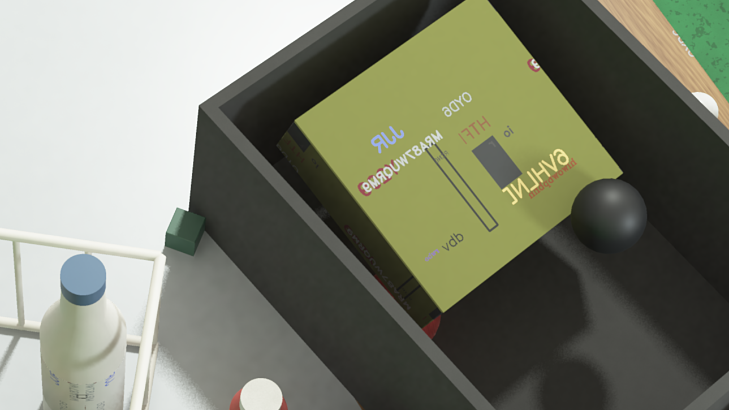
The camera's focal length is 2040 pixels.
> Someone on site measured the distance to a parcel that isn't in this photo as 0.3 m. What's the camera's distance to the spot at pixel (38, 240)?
1.4 m.
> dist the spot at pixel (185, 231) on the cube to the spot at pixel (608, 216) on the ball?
0.3 m.
